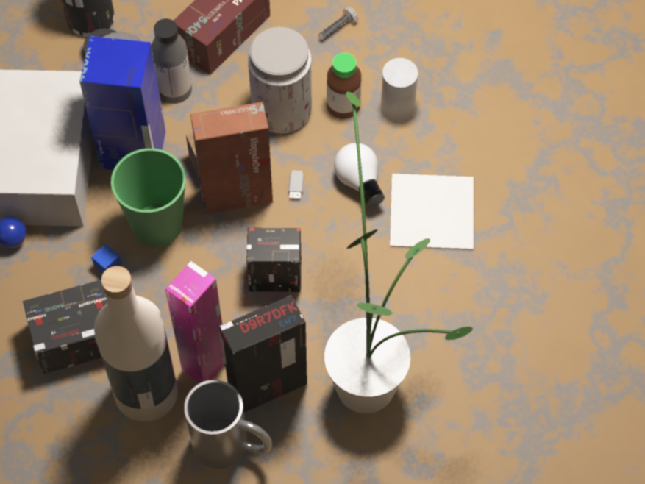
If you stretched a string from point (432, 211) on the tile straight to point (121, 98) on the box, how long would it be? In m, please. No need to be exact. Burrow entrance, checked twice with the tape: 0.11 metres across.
About 0.4 metres

